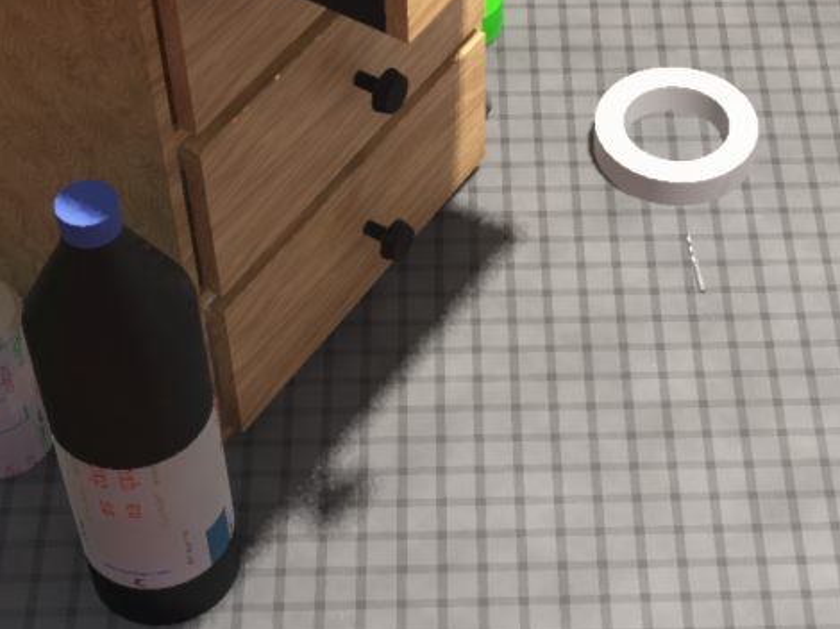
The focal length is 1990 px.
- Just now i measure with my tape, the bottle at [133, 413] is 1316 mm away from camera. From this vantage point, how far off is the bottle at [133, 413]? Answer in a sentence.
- The bottle at [133, 413] is at a depth of 1316 mm.
